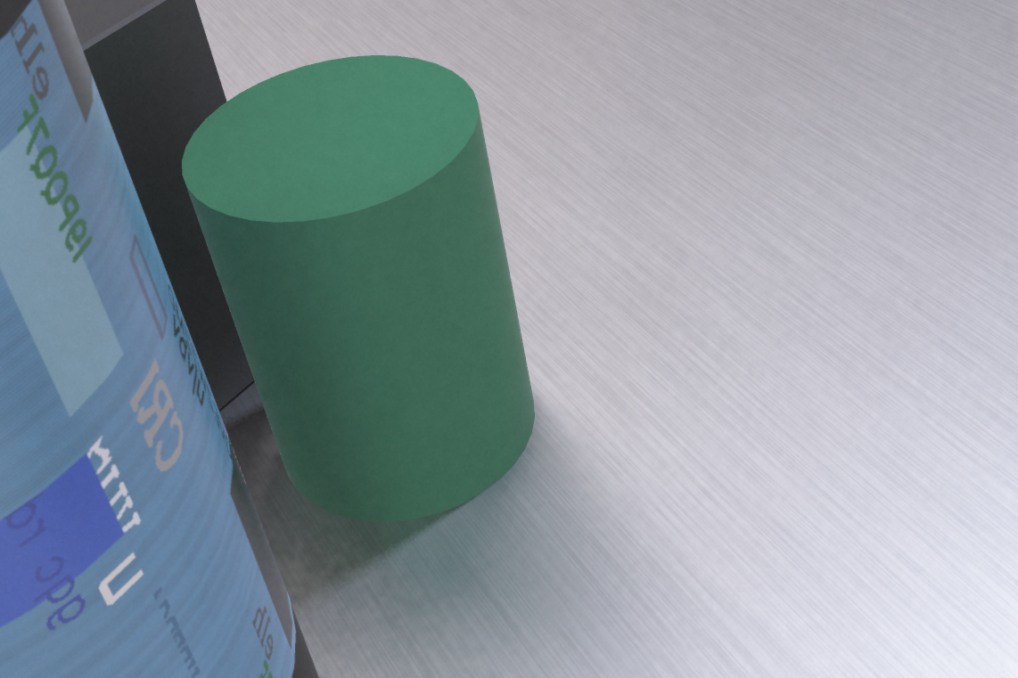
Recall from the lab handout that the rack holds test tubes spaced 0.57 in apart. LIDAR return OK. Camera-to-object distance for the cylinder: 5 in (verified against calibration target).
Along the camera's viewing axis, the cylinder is 5 in out.
